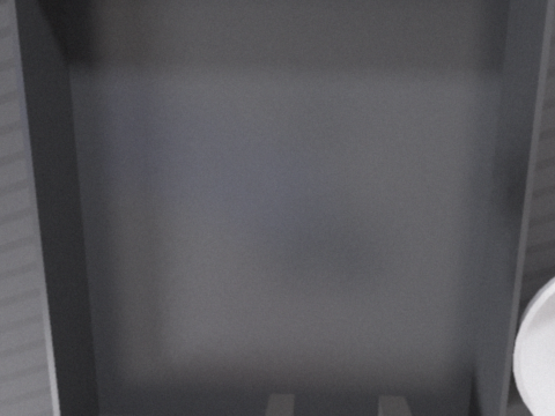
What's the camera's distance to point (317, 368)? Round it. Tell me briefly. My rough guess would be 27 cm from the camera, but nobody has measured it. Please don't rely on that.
Roughly 22 cm from the viewpoint.
